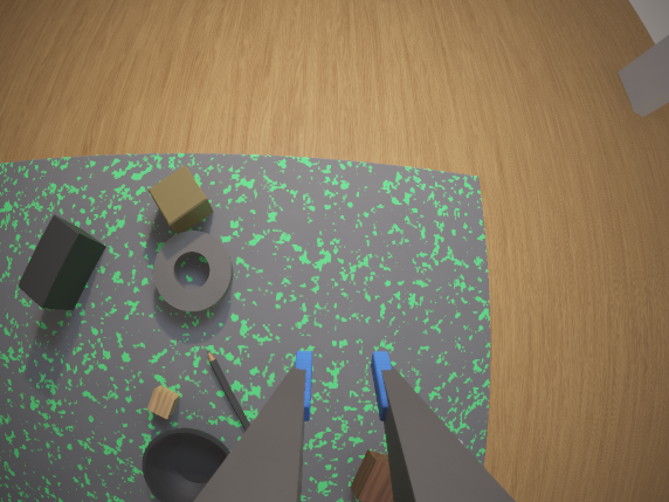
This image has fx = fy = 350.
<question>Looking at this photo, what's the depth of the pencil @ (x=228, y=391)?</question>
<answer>27.2 cm</answer>
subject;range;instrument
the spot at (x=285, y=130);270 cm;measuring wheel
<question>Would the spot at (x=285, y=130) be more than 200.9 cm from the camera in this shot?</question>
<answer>yes</answer>
